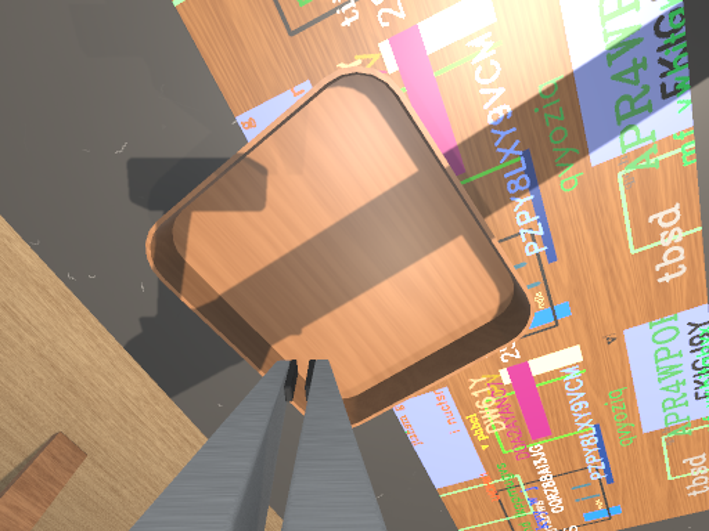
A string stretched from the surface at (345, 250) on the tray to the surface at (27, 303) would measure 129 cm.
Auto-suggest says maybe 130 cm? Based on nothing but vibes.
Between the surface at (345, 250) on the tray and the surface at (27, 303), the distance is 129 cm.
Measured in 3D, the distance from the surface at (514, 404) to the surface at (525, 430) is 3.1 cm.
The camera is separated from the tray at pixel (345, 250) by 24.2 cm.
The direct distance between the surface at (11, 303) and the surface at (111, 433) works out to 54.3 cm.
